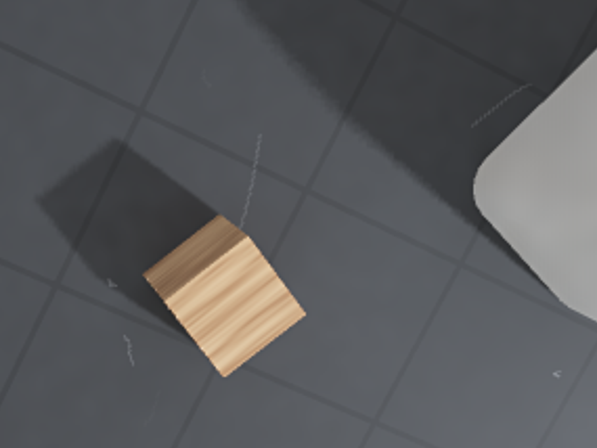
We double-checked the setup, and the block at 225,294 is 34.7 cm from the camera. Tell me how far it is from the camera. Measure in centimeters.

34.7

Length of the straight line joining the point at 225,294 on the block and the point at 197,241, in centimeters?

2.5

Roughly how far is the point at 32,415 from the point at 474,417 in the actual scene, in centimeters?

14.9

